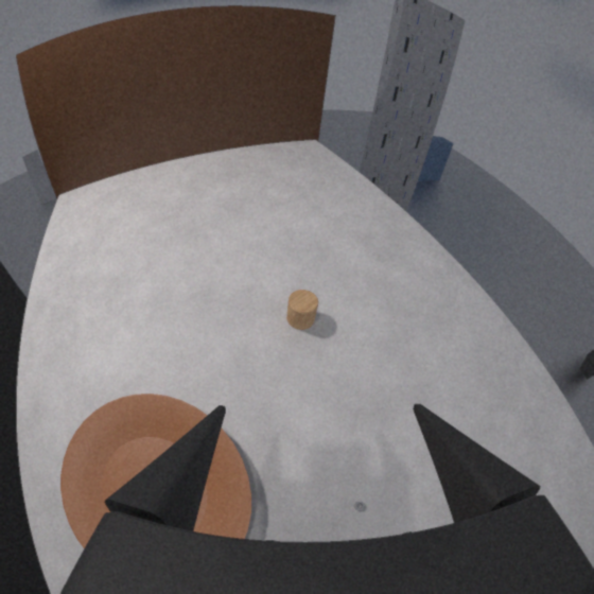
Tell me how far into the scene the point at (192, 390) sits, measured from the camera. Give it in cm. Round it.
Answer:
~32 cm.
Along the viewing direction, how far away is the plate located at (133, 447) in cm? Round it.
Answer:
~26 cm.
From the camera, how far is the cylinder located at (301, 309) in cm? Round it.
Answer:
~36 cm.
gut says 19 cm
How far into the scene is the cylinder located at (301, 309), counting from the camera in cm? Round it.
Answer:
~36 cm.
